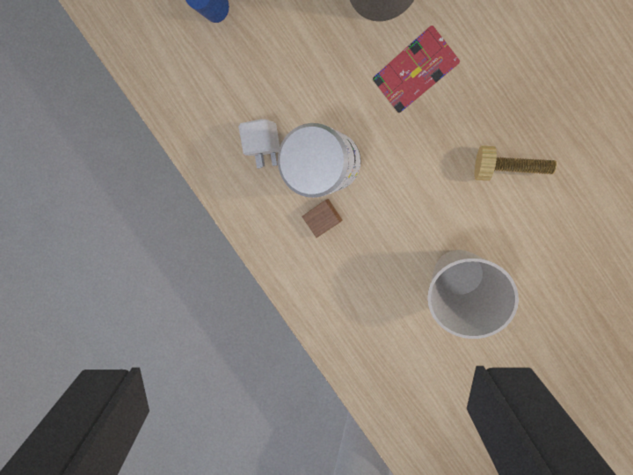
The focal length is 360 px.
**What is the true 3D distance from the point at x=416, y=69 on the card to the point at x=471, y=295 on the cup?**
~11in

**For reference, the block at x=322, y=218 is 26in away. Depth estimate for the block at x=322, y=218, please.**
26in

